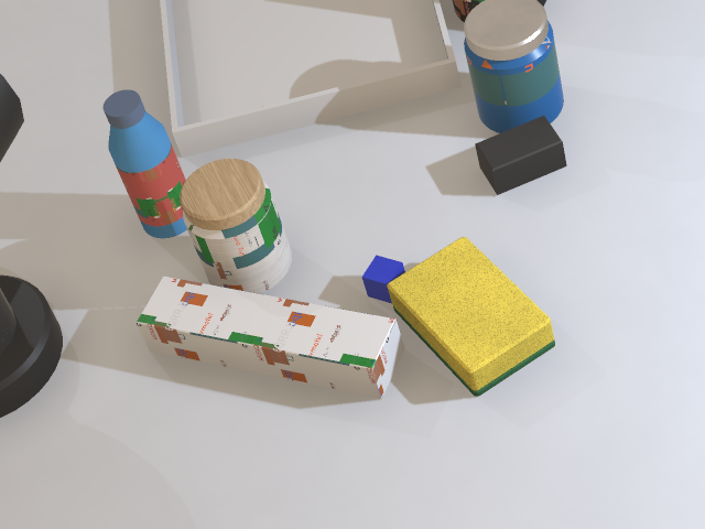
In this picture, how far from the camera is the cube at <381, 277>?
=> roughly 1.31m
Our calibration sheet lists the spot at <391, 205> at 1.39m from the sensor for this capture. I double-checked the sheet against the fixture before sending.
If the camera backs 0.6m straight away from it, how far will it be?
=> 1.99m
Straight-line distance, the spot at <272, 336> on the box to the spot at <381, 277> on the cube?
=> roughly 0.1m
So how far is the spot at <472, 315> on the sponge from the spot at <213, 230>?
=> roughly 0.21m
